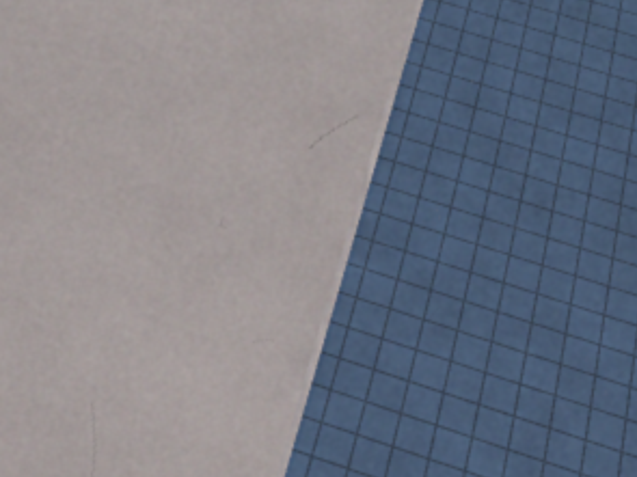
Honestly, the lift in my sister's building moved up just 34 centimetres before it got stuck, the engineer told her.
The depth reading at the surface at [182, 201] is 25.8 centimetres.
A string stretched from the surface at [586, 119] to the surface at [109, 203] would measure 108.9 centimetres.
